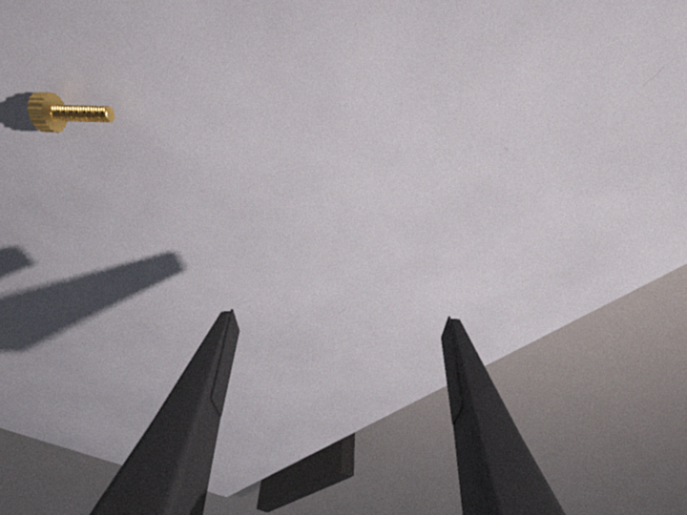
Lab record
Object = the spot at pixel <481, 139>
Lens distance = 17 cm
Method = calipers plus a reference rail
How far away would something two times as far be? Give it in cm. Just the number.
34
